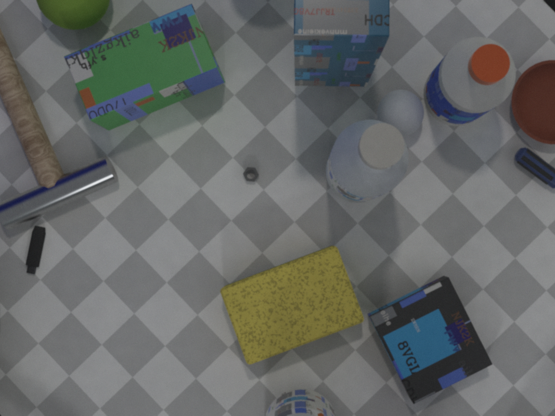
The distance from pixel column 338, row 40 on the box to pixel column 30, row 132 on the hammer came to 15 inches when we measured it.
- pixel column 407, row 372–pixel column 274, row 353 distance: 5.6 inches.
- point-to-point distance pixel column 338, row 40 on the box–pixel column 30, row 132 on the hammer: 15 inches.
